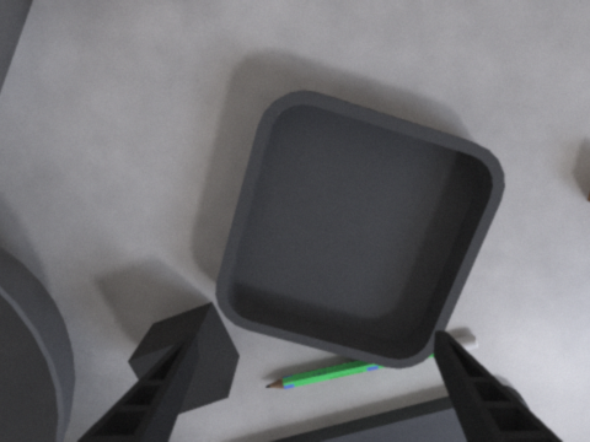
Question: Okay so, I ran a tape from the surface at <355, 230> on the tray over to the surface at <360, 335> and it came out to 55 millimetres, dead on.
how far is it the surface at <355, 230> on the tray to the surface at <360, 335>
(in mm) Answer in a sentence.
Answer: The Euclidean distance from the surface at <355, 230> on the tray to the surface at <360, 335> measures 55 millimetres.

